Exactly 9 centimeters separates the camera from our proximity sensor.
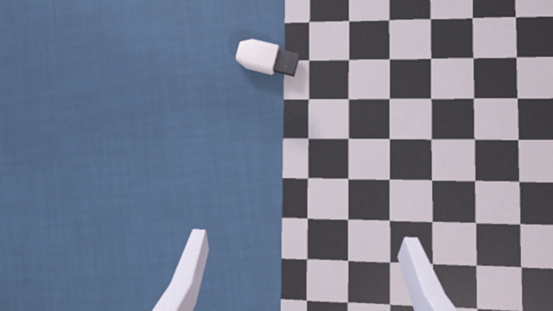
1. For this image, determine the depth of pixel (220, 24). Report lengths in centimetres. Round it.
20 centimeters
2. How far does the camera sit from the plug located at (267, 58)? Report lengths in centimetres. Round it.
19 centimeters
